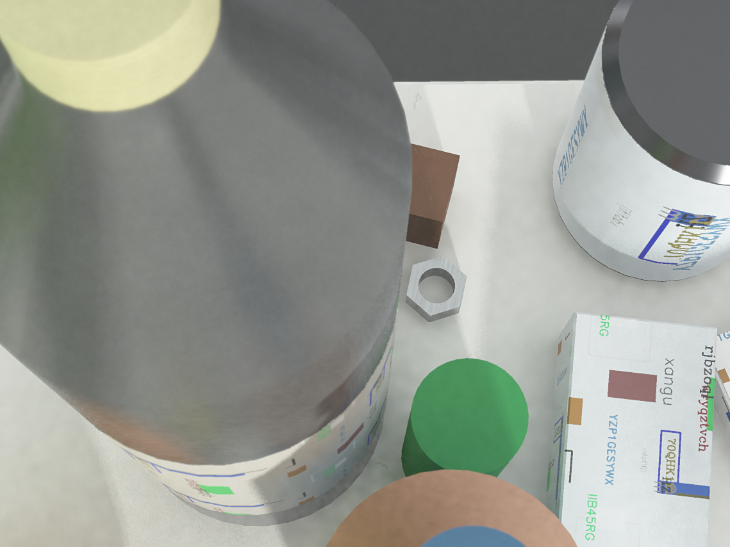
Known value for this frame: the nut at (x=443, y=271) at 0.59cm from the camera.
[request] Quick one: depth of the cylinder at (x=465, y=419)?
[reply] 38.2cm
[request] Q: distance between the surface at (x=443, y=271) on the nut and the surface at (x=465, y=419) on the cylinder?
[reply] 10.1cm
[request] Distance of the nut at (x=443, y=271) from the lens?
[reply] About 47.4cm, going by the photo. Is 0.59cm a typo?
